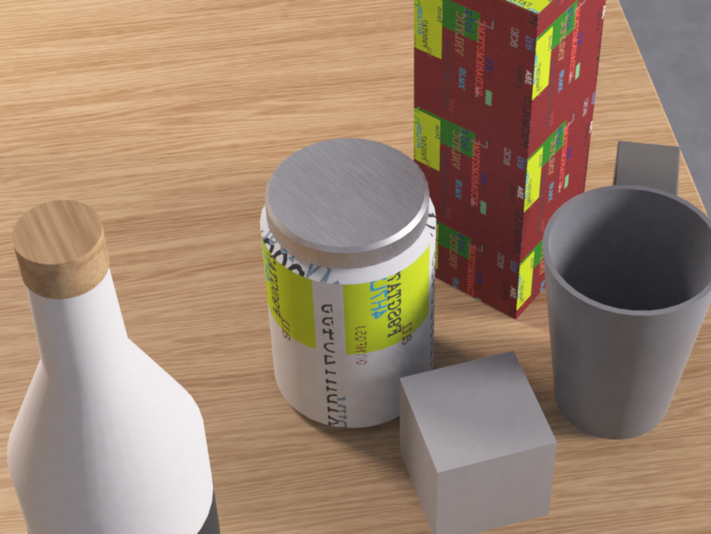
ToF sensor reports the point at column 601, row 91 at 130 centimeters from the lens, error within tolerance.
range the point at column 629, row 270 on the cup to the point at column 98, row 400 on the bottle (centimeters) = 46
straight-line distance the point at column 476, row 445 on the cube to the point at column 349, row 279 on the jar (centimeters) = 13
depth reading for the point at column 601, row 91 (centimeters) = 130
